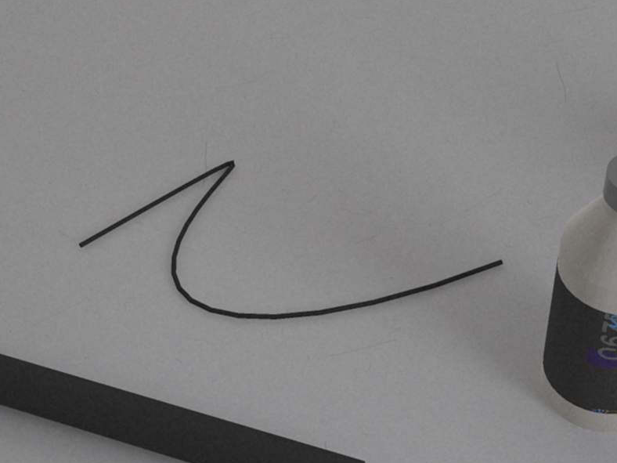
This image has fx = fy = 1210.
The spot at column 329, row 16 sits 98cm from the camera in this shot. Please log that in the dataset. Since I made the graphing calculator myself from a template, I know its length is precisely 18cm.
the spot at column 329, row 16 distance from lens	98cm
